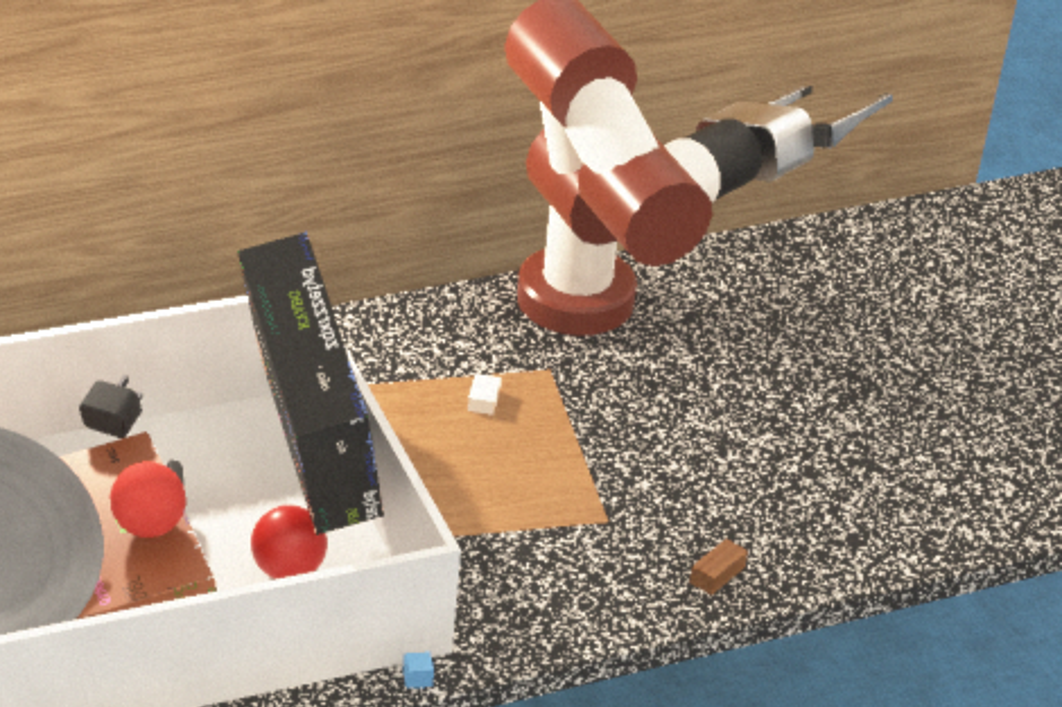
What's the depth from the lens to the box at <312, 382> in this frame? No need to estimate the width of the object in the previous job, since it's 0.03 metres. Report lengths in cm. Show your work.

Physical size: about 6.9 cm
Opposite edges: (274, 394), (352, 370)
Apparent size = sqrt((352 - 274)^2 + (394 - 370)^2) = 82 px
Focal length: about 2700 px
Distance from the camera = focal length * physical size / apparent size = 2700 * 6.9 / 82 = 227.2 cm
